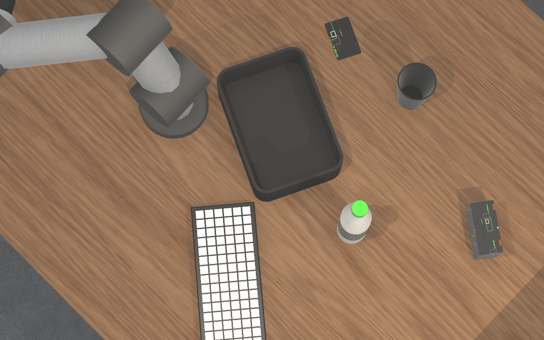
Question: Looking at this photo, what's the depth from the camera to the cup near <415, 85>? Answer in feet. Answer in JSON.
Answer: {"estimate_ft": 8.4}

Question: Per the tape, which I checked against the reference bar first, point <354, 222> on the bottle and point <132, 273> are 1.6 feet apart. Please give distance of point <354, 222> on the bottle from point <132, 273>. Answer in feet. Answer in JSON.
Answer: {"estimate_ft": 1.6}

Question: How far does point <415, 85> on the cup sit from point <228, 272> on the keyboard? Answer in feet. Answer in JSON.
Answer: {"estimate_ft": 1.9}

